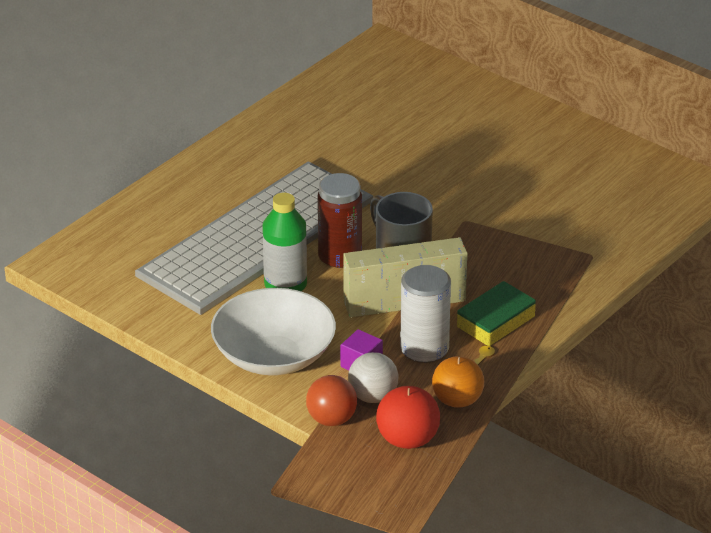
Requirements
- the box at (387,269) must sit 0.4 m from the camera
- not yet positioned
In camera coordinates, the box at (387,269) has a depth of 3.33 m.
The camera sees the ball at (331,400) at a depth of 3.15 m.
